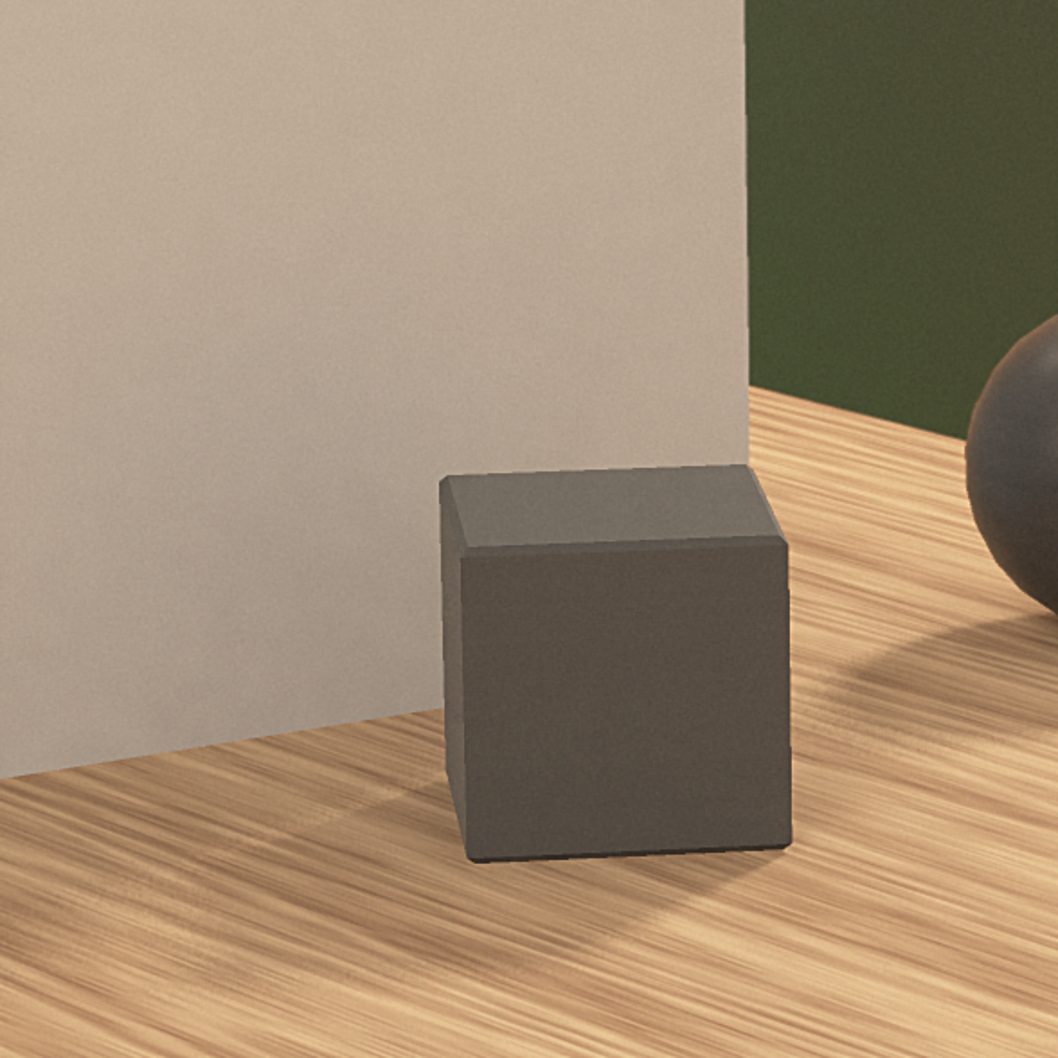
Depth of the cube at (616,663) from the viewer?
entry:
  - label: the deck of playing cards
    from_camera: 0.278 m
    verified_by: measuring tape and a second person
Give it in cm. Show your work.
Physical size ≈ 4.6 cm
Edges: (443, 670), (789, 657)
Size in the image = √((789 − 443)² + (670 − 657)²) = 346 px
Focal length ≈ 6930 px
Depth = focal length × physical size / size in the image = 6930 × 4.6 / 346 = 92.1 cm
